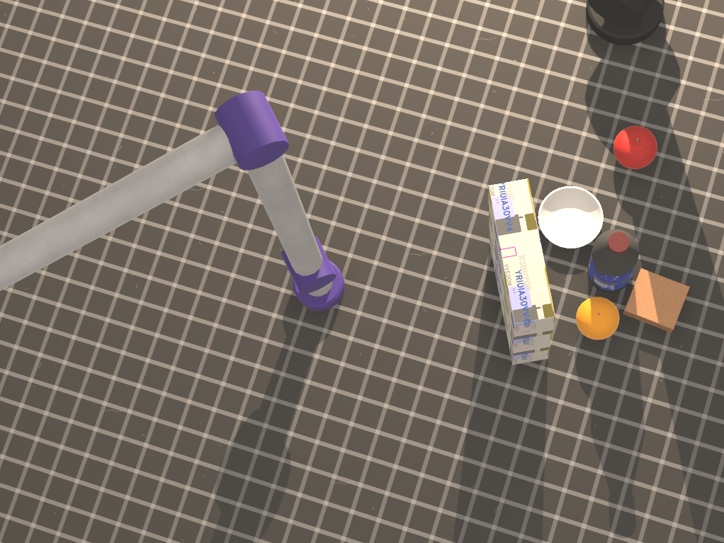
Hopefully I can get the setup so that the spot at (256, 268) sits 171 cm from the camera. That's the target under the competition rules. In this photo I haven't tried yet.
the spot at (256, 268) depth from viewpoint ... 237 cm.
